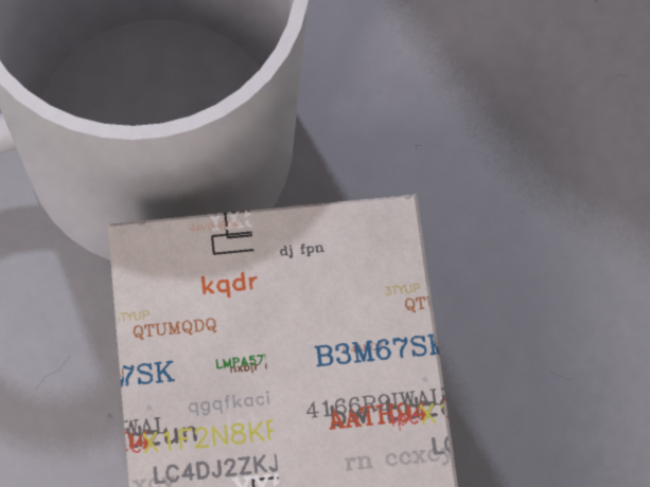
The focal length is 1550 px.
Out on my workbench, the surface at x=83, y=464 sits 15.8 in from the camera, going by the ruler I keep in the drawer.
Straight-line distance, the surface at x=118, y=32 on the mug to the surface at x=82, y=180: 3.6 in.
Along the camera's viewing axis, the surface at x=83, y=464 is 15.8 in out.
